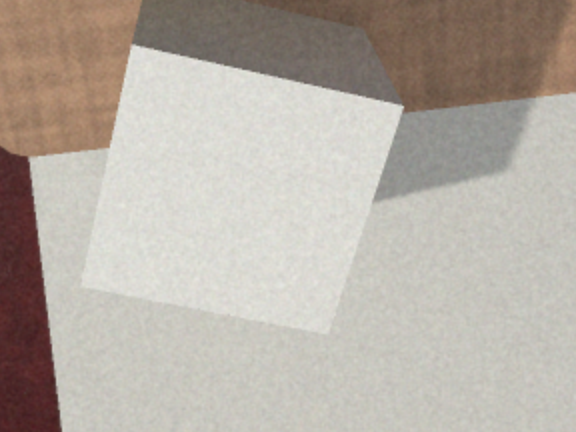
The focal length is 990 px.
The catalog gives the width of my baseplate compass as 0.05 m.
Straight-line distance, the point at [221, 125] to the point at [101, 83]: 0.07 m.
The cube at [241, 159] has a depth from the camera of 0.21 m.
